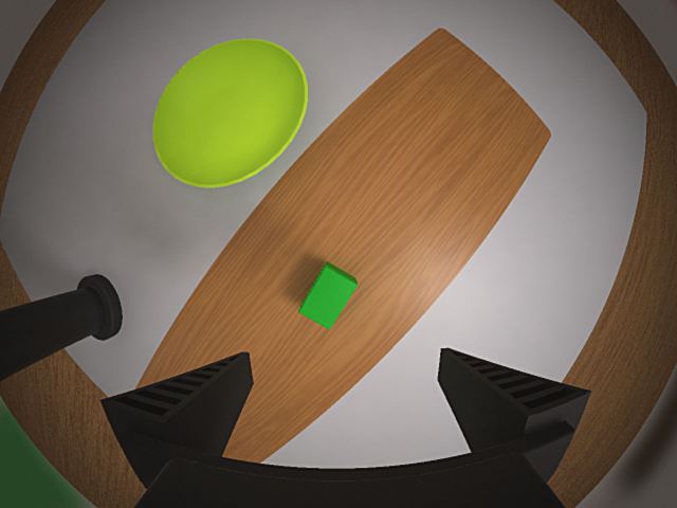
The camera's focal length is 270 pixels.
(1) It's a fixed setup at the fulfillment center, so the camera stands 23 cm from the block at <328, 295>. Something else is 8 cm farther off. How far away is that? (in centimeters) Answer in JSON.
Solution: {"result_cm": 31}
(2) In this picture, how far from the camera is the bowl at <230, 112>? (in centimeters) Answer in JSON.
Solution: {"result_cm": 24.6}
